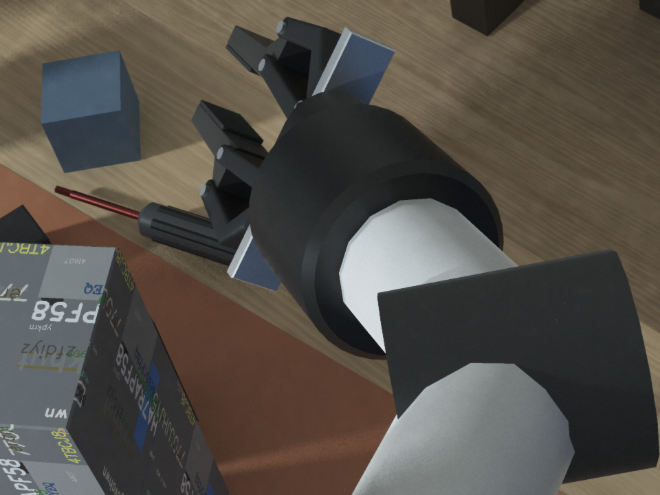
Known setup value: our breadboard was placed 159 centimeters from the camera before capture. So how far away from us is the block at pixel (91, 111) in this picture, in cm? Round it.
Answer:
Approximately 83 centimeters.
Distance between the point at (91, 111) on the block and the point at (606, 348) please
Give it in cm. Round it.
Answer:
Approximately 49 centimeters.
